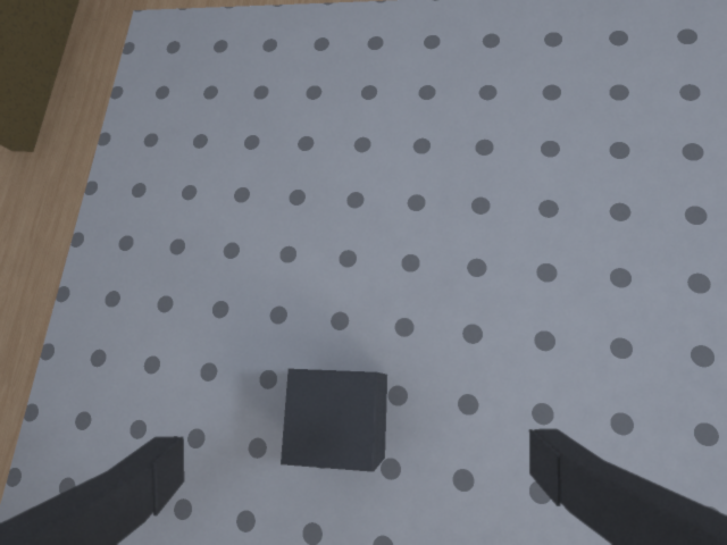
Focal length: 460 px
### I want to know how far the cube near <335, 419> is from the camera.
241 mm

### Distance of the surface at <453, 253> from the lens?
303 mm

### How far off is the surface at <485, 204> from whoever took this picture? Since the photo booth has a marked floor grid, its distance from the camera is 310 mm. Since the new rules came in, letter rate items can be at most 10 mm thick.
310 mm

